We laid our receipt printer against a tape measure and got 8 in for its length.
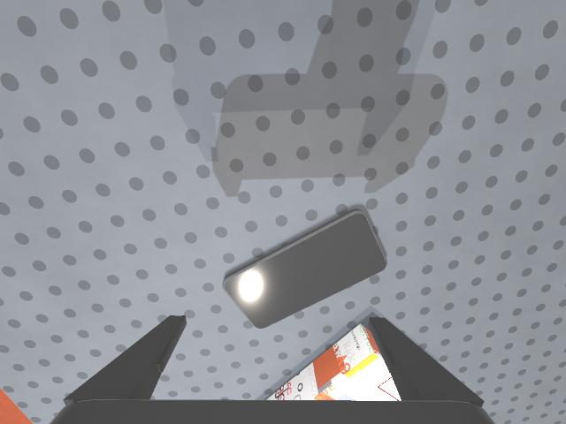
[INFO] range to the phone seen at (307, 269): 8 in
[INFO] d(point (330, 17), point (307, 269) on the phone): 8 in
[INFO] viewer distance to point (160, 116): 7 in
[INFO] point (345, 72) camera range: 7 in
